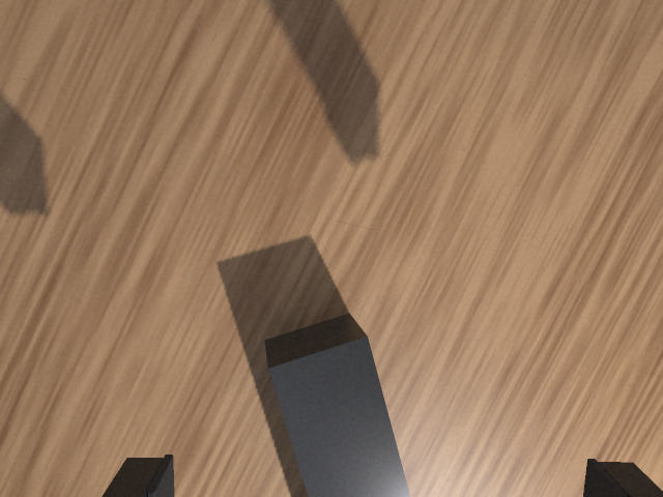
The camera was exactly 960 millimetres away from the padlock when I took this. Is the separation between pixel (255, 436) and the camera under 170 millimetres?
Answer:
no
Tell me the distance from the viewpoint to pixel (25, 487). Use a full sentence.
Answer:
Pixel (25, 487) sits 195 millimetres from the camera.
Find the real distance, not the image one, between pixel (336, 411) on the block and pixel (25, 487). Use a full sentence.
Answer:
The distance from pixel (336, 411) on the block to pixel (25, 487) is 123 millimetres.
